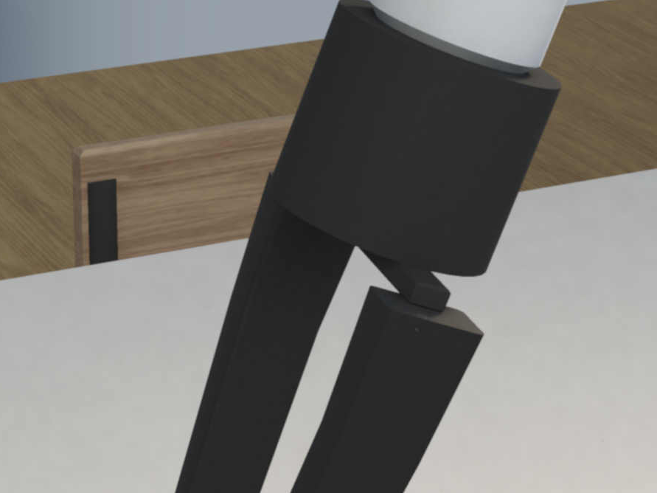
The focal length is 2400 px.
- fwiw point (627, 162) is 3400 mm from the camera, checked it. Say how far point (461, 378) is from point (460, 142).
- ~43 mm.
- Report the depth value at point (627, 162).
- 3400 mm.
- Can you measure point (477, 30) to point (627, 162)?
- ~2990 mm.
